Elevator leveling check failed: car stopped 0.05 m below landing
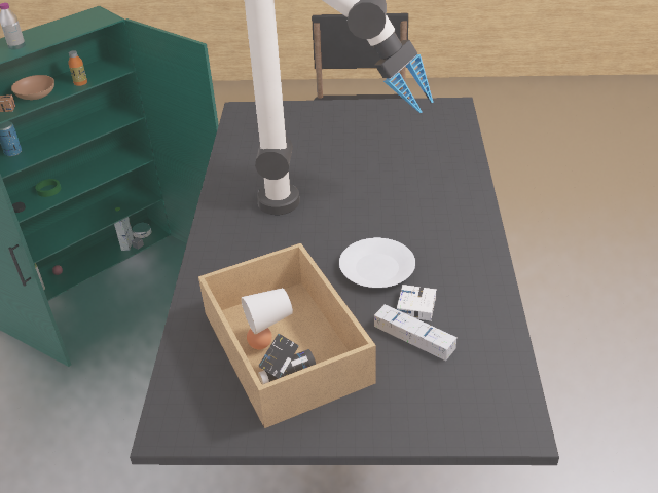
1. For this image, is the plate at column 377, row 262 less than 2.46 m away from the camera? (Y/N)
Y
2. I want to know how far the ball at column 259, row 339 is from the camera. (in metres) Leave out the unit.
1.71
